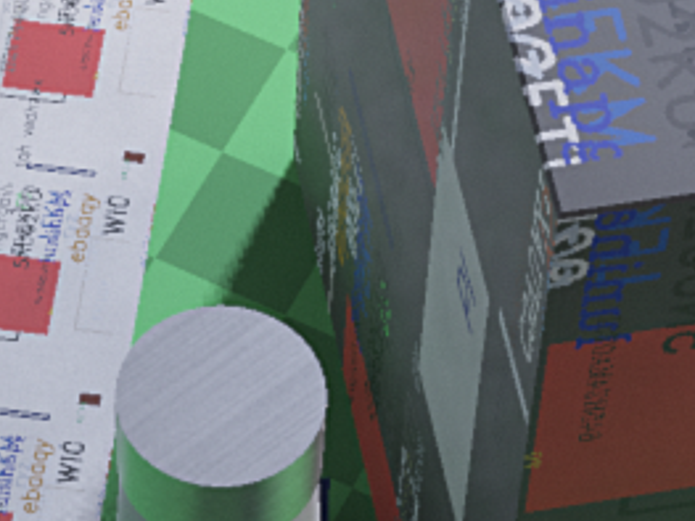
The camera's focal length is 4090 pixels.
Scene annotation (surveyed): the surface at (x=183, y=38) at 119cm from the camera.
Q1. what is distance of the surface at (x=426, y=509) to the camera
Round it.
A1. 101cm

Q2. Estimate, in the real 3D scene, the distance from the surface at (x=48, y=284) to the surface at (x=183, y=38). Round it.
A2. 9cm

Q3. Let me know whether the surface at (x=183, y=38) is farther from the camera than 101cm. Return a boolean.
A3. true

